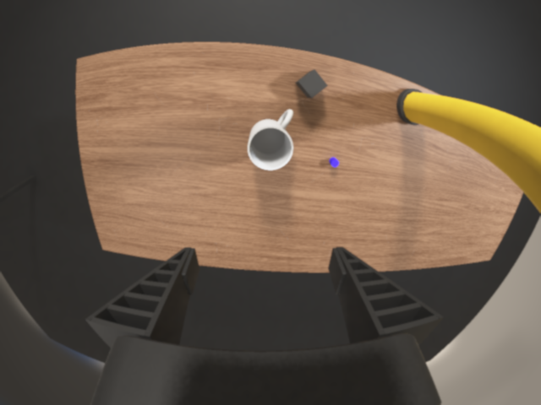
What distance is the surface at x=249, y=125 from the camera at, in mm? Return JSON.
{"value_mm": 459}

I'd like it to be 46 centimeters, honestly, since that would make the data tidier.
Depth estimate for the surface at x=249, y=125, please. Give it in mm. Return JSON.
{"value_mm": 459}

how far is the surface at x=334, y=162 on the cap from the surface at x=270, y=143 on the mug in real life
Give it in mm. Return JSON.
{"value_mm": 147}

